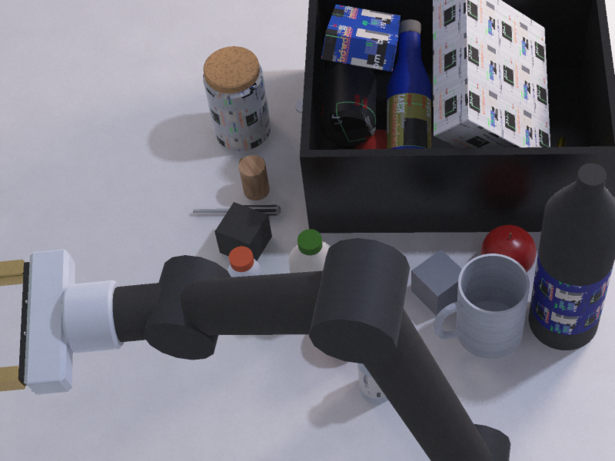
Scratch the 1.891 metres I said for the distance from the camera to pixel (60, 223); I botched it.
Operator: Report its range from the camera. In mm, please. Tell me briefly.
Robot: Along the camera's viewing axis, pixel (60, 223) is 1690 mm out.
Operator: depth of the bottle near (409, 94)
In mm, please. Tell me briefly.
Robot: The camera is separated from the bottle near (409, 94) by 1607 mm.
